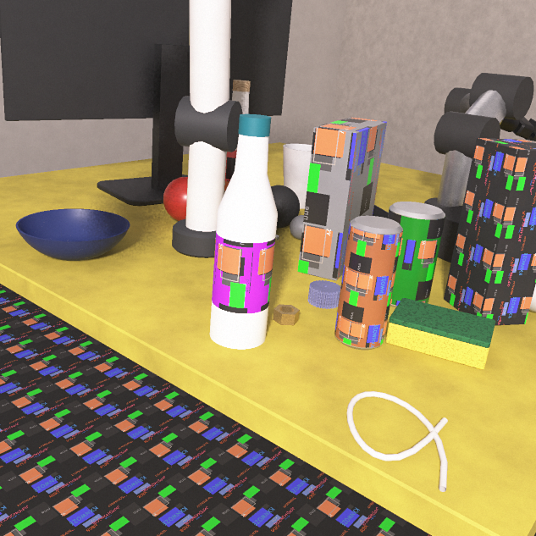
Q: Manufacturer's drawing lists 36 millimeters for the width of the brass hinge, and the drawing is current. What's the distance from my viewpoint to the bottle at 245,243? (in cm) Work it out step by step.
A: Physical size ~ 5.9 cm
Endpoints: (216, 228), (275, 234)
Size in the image = sqrt((275 - 216)**2 + (234 - 228)**2) = 59 px
Focal length ~ 600 px
Distance from the camera = focal length * physical size / size in the image = 600 * 5.9 / 59 = 60.0 cm
